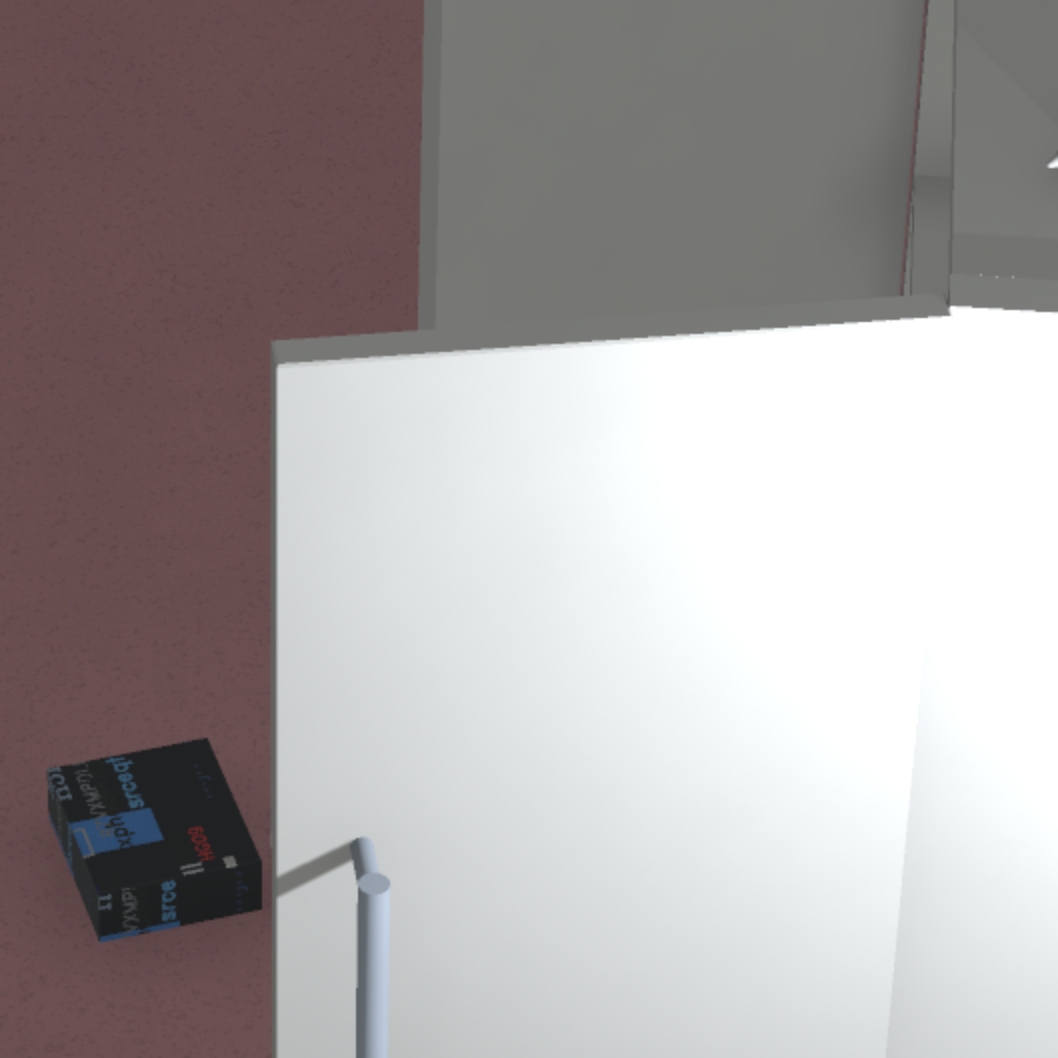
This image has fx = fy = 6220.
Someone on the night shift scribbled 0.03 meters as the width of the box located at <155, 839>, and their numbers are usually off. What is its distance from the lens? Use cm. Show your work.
True span ≈ 7.5 cm
Edge pixels: (65, 857), (243, 821)
Apparent span = √((243 − 65)² + (857 − 821)²) = 182 px
Distance = focal length × true span / apparent span = 6220 × 7.5 / 182 = 256.3 cm
